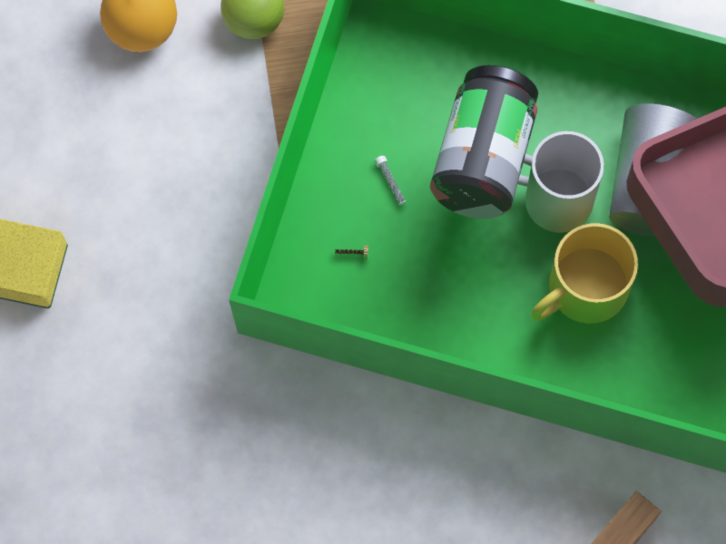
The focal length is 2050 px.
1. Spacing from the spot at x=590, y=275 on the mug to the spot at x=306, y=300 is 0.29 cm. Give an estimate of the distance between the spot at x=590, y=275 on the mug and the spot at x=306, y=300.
I think there's been a mix-up: it looks like 0.29 meters, not 0.29 cm.
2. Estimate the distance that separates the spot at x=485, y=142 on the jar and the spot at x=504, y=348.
~0.23 meters
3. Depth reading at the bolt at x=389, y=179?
~2.12 meters
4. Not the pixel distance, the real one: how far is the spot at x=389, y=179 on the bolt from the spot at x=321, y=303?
~0.15 meters
